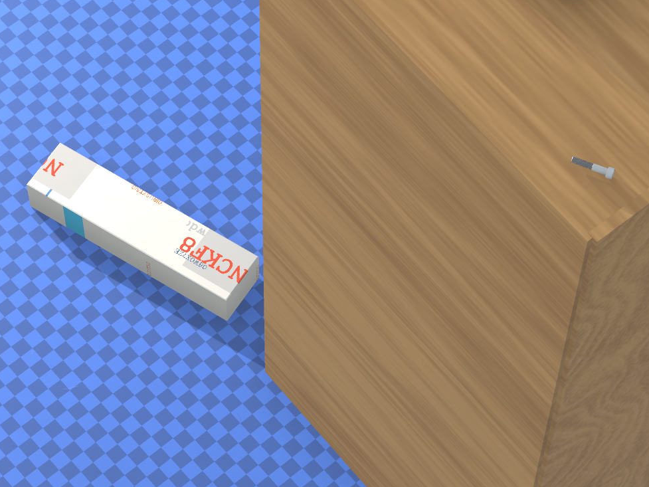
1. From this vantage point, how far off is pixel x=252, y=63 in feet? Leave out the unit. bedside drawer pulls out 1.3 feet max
7.1
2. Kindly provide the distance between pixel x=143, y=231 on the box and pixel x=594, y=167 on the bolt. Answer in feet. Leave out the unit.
2.4
